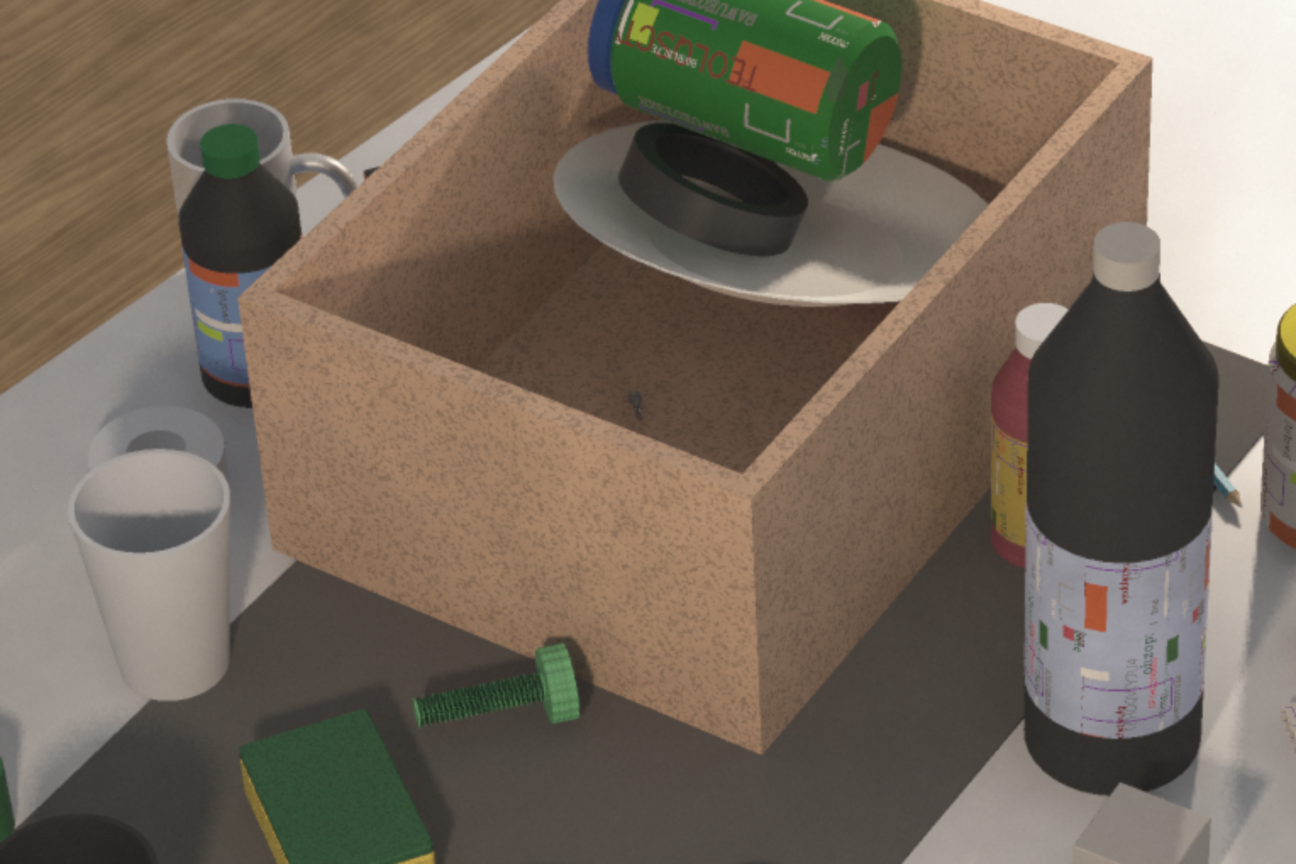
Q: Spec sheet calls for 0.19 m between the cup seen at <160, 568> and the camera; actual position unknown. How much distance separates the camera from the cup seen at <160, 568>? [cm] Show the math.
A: True span ≈ 12.5 cm
Endpoints: (149, 449), (149, 697)
Span in pixels = 697 - 449 = 248 px
Focal length ≈ 4520 px
Distance = focal length * true span / span in pixels = 4520 * 12.5 / 248 = 227.8 cm
